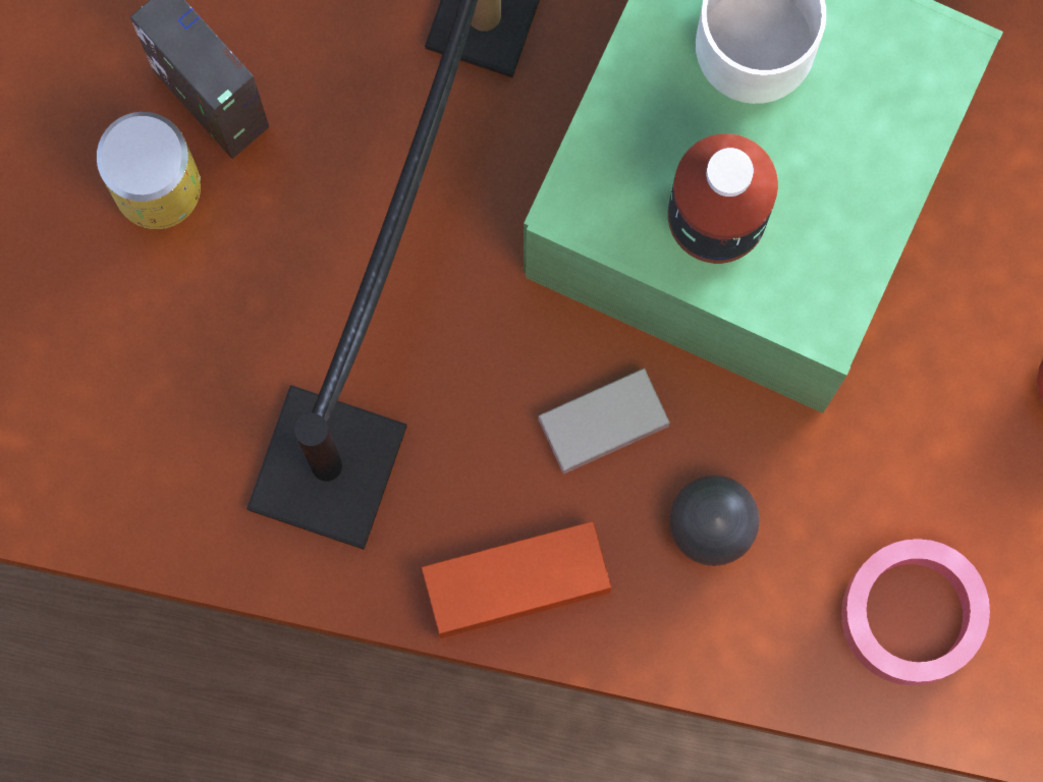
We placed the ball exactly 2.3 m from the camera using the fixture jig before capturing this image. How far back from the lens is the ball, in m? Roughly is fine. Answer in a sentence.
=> That's 2.3 m.
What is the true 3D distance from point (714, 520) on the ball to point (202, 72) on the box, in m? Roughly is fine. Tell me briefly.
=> 0.4 m
